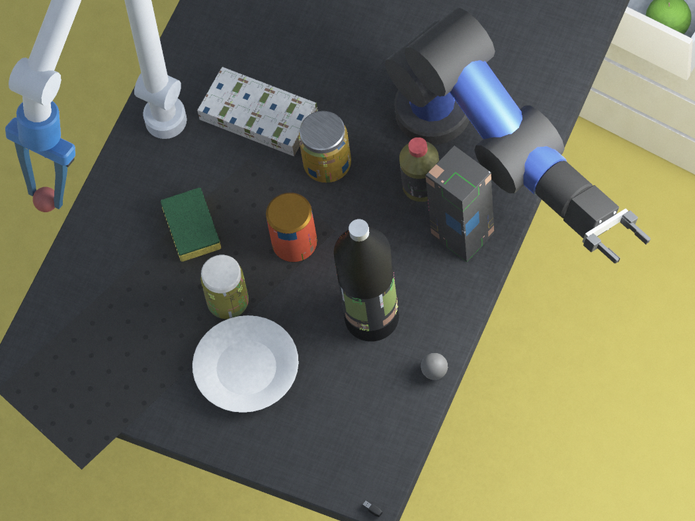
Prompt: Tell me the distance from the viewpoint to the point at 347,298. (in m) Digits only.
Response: 4.4

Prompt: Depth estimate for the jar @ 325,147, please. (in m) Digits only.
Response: 4.56

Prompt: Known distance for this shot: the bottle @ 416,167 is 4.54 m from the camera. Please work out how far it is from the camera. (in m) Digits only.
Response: 4.54

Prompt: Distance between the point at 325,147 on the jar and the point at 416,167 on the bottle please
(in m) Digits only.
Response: 0.15

